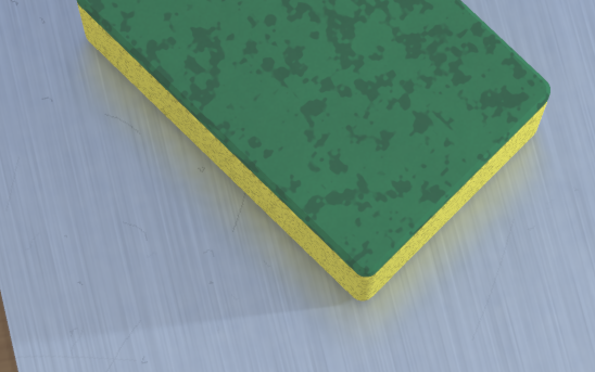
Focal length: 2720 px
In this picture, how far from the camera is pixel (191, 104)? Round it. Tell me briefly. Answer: Close to 0.6 m.
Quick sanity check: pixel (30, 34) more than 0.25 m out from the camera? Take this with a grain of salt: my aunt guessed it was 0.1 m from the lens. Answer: yes
